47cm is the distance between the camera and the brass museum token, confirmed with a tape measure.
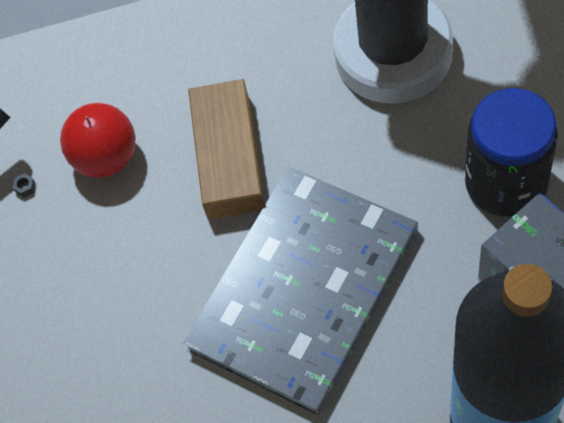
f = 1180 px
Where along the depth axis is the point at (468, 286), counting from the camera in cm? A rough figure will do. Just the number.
109

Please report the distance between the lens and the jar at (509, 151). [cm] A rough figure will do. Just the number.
102

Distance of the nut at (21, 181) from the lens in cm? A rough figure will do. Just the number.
119

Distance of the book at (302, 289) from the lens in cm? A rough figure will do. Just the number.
108

